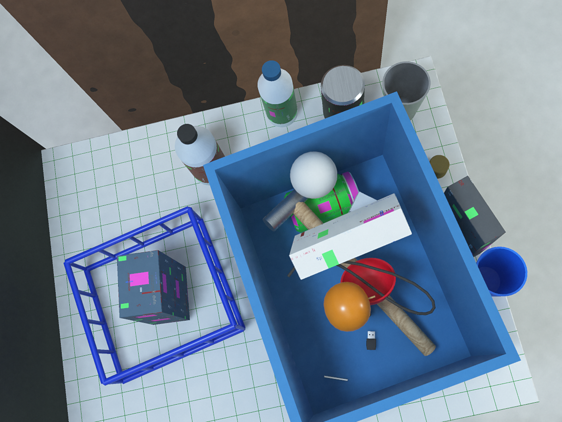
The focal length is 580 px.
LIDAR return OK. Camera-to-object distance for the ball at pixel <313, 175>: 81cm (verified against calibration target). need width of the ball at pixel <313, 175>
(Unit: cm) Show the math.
Distance from the camera = 81.0 cm (given)
Opposite edges: (290, 175), (336, 175)
Apparent size = 336 - 290 = 46 px
Physical size = distance from the camera × apparent size / focal length = 81.0 × 46 / 580 = 6.4 cm
